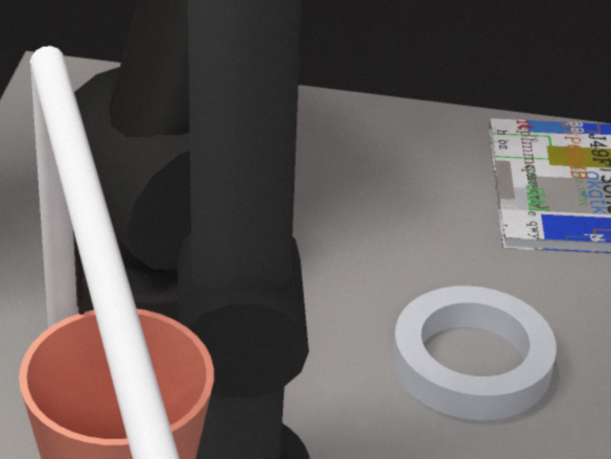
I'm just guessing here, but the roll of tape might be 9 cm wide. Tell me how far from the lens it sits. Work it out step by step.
Actual span: about 11.0 cm
Edges: (394, 336), (552, 369)
Span in the image = sqrt((552 - 394)^2 + (369 - 336)^2) = 161 px
Focal length: about 1610 px
Depth = focal length * actual span / span in the image = 1610 * 11.0 / 161 = 110.0 cm
